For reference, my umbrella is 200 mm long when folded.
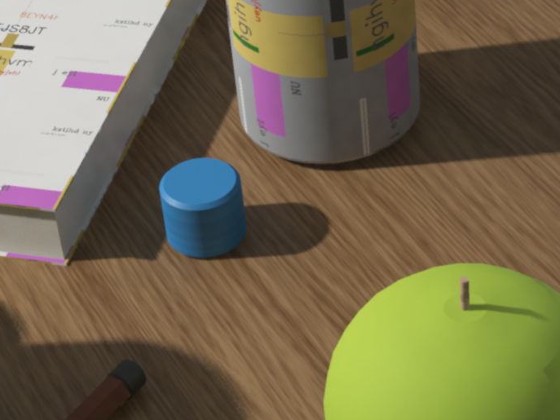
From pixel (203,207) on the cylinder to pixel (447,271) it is 131 mm.
